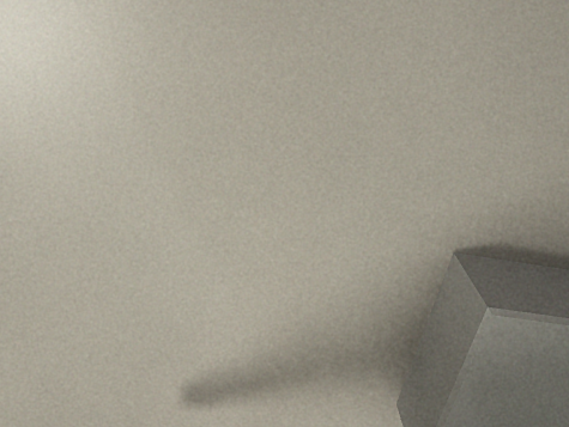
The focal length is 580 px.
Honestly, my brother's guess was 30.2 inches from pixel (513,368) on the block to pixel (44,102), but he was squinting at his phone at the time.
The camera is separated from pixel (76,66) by 3.5 inches.
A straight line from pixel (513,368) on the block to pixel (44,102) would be 3.4 inches long.
